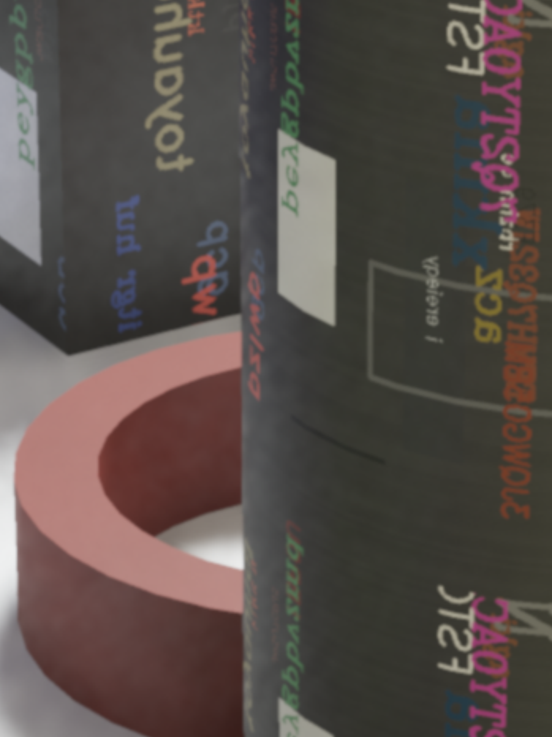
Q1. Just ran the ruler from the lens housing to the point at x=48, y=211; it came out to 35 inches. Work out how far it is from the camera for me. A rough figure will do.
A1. It's 35 inches away.

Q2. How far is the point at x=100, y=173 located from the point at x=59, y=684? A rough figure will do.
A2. 6 inches

